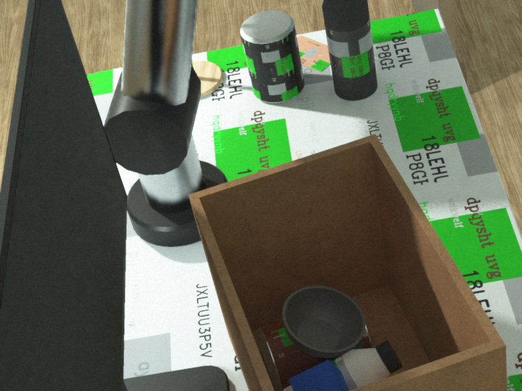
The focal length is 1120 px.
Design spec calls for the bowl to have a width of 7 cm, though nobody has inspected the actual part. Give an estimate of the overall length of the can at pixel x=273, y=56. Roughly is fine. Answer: 13 cm.
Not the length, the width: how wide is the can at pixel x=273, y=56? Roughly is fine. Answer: 7 cm.
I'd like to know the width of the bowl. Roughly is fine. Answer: 8 cm.
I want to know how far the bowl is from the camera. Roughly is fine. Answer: 113 cm.
